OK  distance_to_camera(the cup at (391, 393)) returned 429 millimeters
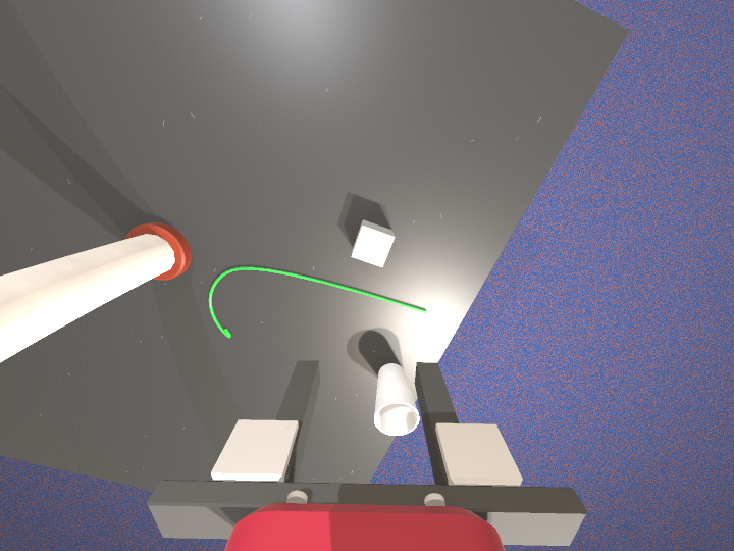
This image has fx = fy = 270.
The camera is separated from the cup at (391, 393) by 429 millimeters.
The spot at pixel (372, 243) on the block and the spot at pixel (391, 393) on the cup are 238 millimeters apart.
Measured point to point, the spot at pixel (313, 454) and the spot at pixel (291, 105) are 660 millimeters apart.
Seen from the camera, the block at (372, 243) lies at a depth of 379 millimeters.
